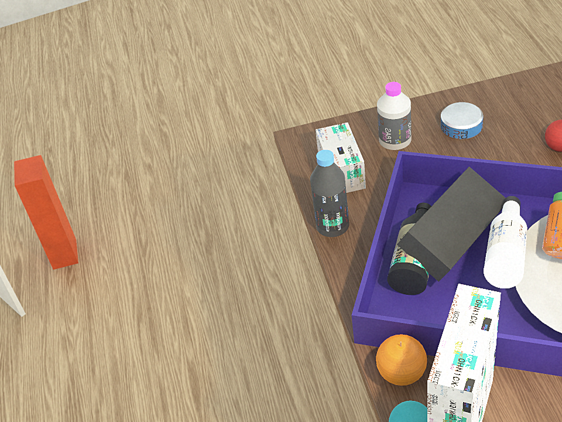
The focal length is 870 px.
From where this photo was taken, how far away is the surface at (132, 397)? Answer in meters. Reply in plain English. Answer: The surface at (132, 397) has a depth from the camera of 2.3 metres.
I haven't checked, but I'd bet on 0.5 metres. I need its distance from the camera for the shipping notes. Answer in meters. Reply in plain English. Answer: The surface at (132, 397) sits 2.3 metres from the camera.
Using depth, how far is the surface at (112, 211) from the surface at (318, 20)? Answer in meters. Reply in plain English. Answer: The straight-line distance between the surface at (112, 211) and the surface at (318, 20) is 1.2 metres.
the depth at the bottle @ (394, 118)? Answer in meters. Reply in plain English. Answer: The depth of the bottle @ (394, 118) is 1.7 metres.
